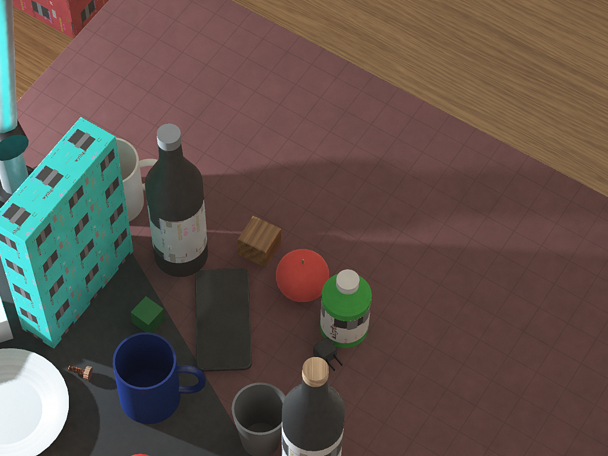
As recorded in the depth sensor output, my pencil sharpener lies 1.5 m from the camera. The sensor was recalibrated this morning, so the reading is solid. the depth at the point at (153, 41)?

about 2.43 m

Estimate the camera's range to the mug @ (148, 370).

about 2.14 m

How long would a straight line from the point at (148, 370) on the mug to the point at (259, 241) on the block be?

about 0.23 m

